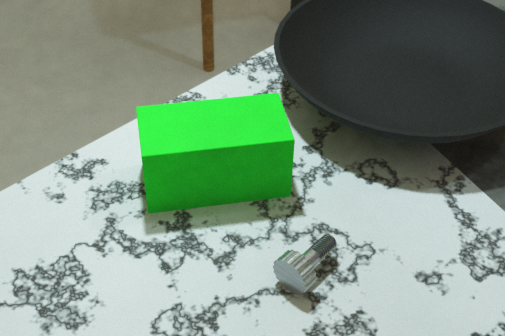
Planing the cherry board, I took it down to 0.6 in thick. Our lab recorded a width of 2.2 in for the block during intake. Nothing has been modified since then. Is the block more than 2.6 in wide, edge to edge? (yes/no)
No.

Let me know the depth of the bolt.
9.8 in.

